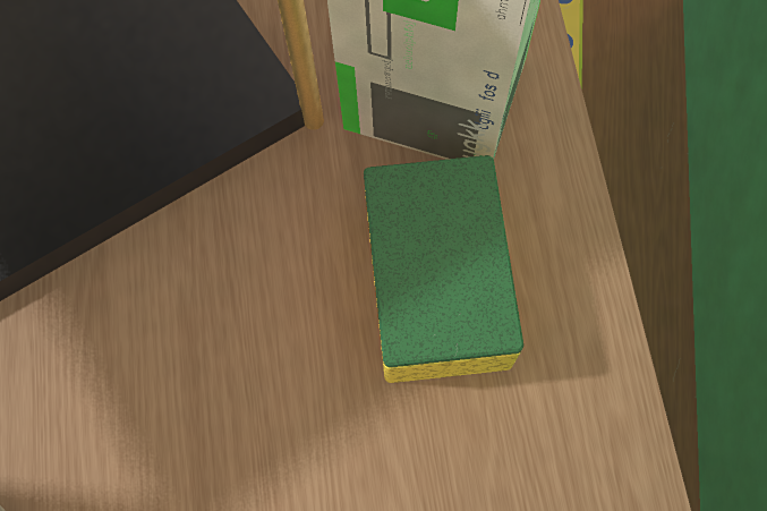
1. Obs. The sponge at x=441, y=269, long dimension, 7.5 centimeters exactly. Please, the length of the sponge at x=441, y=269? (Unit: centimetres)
7.5 centimeters
